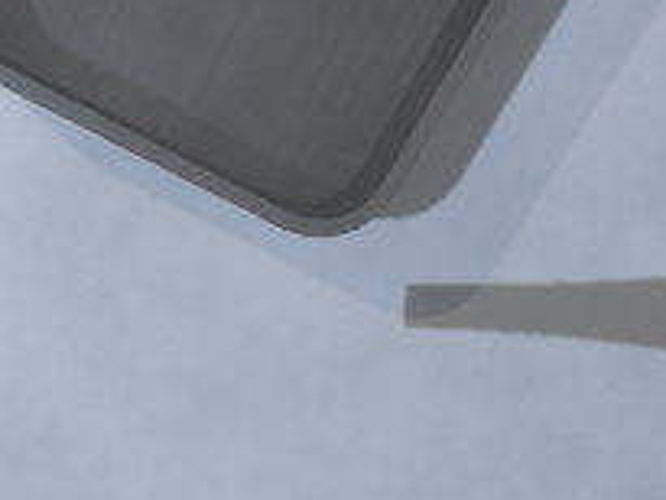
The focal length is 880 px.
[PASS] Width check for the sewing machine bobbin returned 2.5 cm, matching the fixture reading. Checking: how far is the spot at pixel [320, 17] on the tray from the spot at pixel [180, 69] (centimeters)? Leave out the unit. 4
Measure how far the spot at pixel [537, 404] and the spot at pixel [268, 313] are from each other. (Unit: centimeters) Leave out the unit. 8
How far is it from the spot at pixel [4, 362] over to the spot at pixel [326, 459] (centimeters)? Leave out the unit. 10
